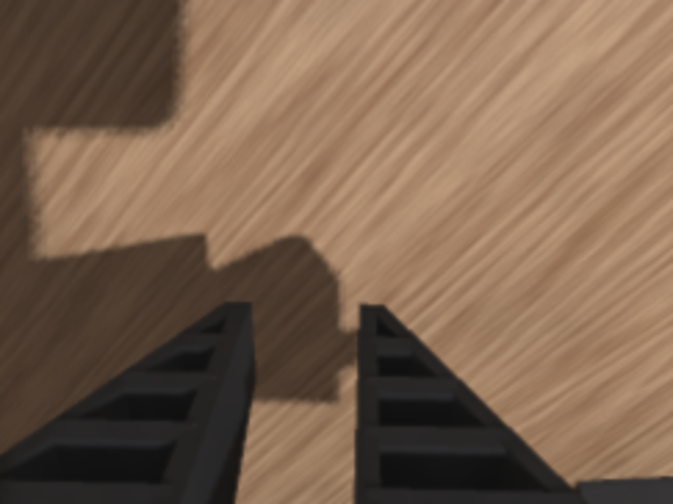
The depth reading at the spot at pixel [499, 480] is 9.1 centimetres.
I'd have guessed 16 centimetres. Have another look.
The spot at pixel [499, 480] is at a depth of 9.1 centimetres.
